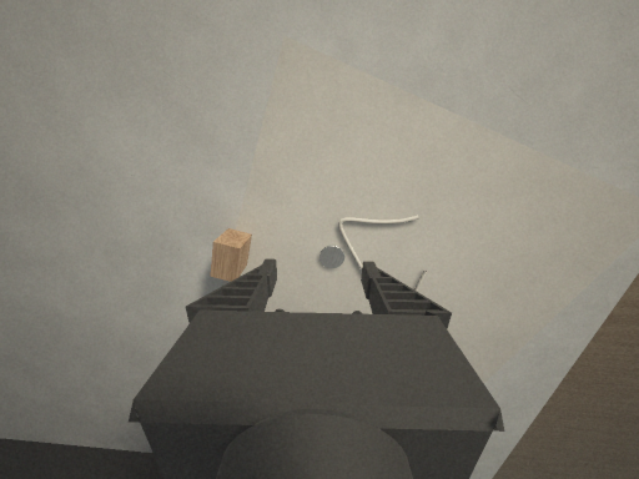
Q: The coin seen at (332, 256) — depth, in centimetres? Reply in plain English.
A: Close to 22.5 centimetres.
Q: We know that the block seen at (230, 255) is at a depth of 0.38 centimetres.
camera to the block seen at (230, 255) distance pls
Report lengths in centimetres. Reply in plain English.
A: About 19.6 centimetres, going by the photo. Is 0.38 centimetres a typo?
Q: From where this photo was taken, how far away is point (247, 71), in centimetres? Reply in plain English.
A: I'd say 17 centimetres.
